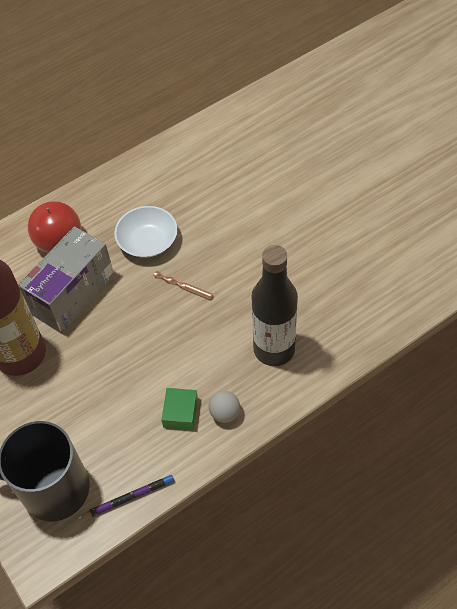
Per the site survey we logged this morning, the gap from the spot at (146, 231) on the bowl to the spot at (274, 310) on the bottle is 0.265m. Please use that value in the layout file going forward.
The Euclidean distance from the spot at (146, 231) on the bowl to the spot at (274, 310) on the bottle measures 0.265m.
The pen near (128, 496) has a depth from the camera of 0.869m.
